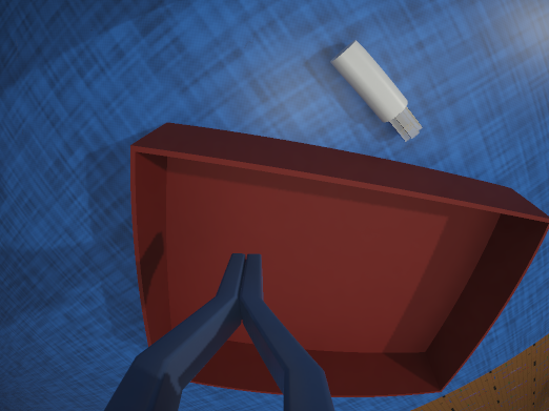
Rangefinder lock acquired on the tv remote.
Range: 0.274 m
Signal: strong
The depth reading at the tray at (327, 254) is 0.187 m.
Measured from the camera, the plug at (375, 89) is 0.135 m away.
